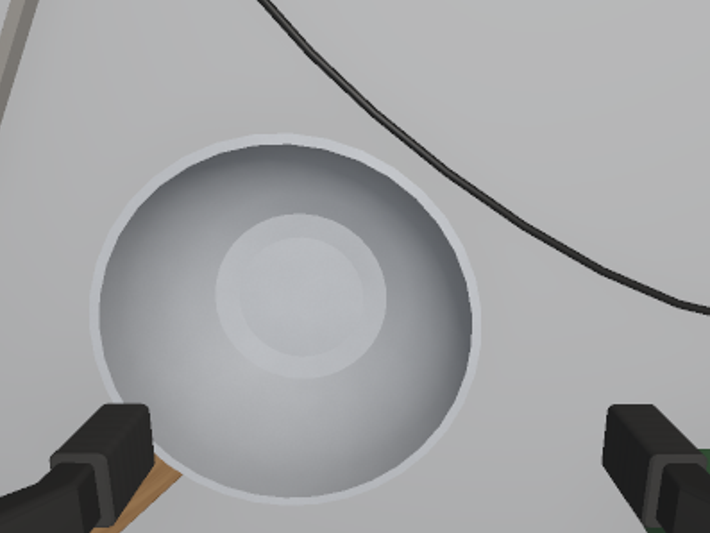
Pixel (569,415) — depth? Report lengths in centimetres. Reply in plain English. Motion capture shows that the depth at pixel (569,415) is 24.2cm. Along the camera's viewing axis, pixel (569,415) is 24.2cm out.
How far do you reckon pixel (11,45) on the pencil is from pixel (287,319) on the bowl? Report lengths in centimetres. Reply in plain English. Pixel (11,45) on the pencil and pixel (287,319) on the bowl are 13cm apart.
